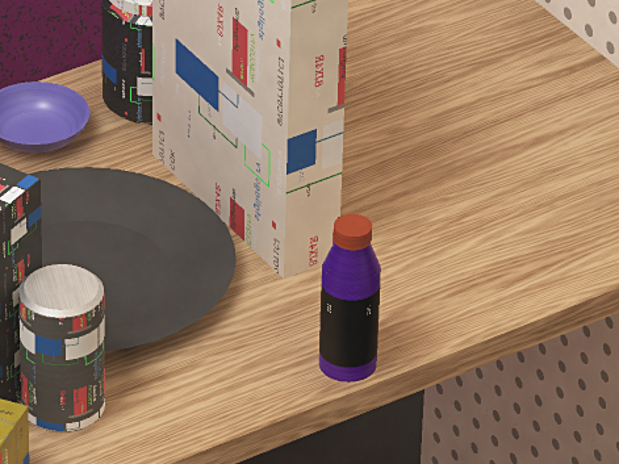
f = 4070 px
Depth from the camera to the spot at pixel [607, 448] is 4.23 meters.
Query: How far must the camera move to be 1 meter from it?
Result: 3.23 meters
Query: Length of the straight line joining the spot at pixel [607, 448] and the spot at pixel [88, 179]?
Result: 0.73 meters
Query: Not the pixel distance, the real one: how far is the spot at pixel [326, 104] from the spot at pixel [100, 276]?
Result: 0.27 meters
